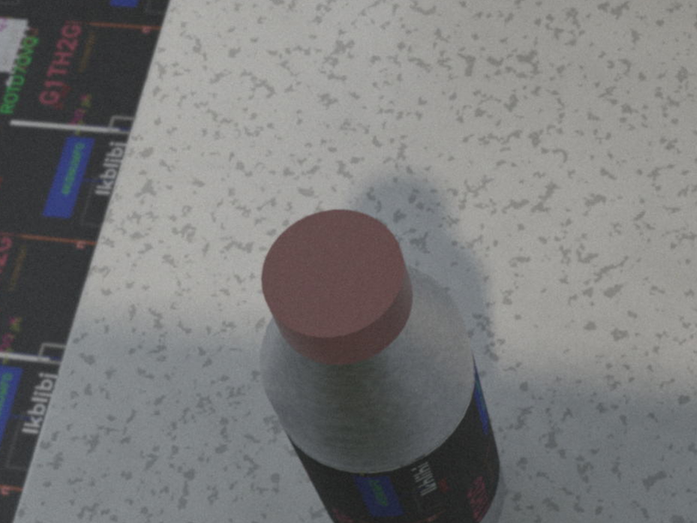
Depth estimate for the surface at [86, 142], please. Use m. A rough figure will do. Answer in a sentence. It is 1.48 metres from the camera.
That's 1.48 metres.

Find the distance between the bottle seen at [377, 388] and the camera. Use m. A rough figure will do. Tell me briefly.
0.37 metres from the camera.

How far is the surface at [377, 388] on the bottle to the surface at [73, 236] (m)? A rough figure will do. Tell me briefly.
1.09 metres

